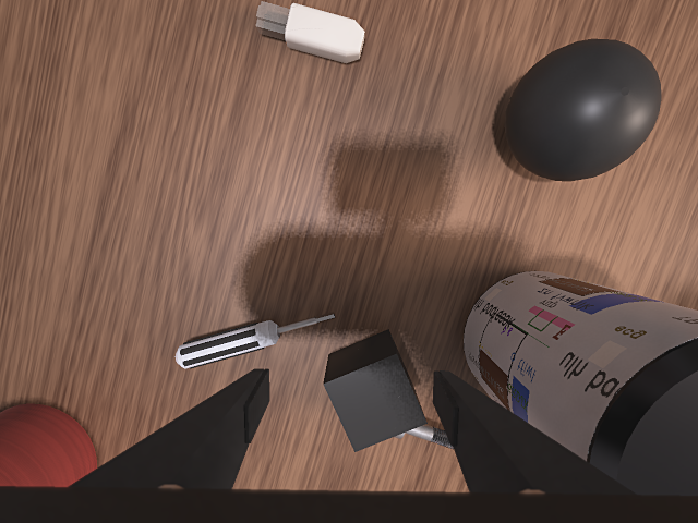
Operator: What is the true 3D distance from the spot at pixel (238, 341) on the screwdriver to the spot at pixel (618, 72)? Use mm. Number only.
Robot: 197
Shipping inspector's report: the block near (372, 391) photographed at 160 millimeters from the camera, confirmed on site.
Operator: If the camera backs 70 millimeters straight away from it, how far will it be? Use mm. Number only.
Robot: 230
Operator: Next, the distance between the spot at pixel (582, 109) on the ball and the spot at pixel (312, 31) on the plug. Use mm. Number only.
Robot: 120
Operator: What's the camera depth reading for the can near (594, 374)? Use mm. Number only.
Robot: 96
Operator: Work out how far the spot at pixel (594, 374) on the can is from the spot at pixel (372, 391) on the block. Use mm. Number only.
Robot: 90
